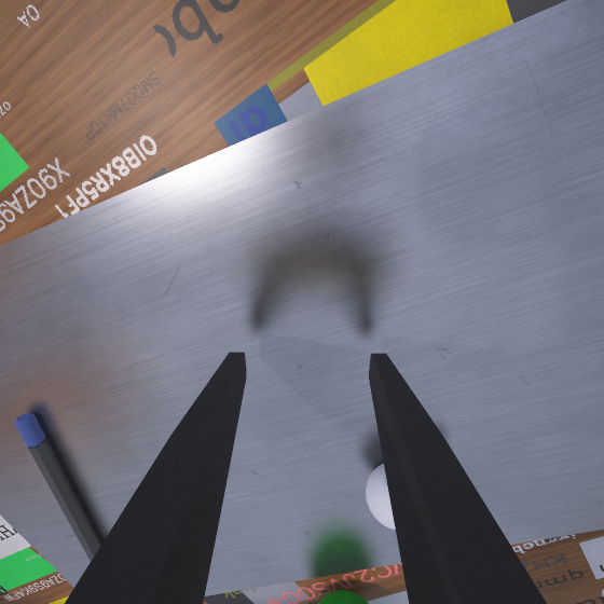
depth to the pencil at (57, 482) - 16 cm.
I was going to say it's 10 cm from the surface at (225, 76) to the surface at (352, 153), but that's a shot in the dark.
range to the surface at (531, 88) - 10 cm.
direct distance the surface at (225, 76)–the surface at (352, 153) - 4 cm.
